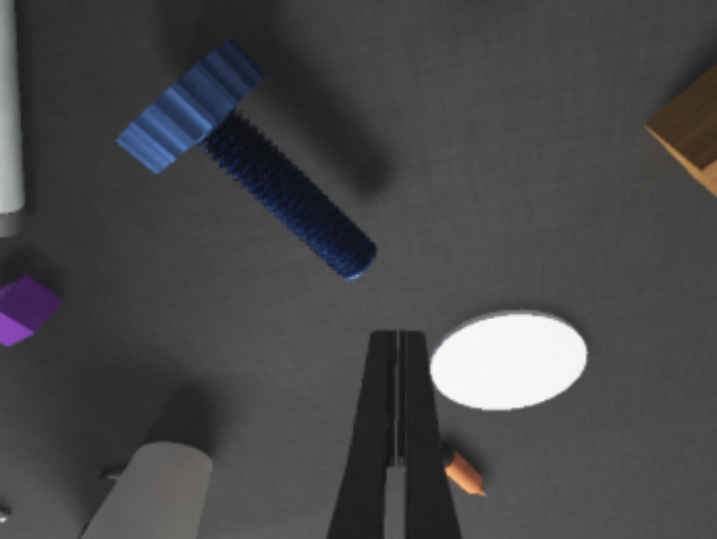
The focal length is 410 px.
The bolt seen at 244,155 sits 13.9cm from the camera.
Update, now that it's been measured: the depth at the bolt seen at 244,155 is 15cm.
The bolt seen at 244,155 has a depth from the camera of 15cm.
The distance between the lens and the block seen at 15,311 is 24cm.
